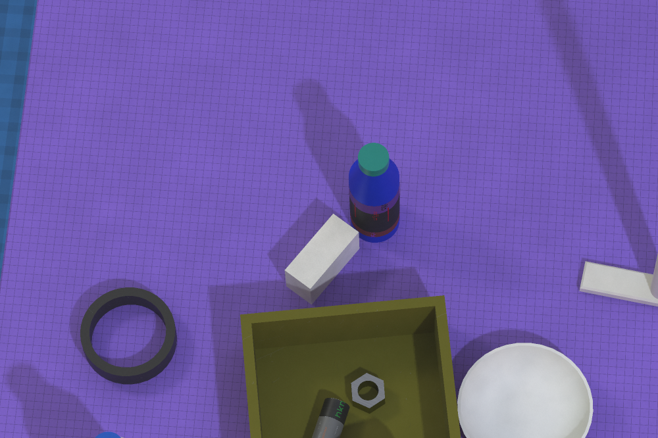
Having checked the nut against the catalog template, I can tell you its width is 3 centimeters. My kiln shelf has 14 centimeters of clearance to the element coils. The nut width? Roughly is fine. 3 centimeters
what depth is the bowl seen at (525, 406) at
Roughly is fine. 269 centimeters
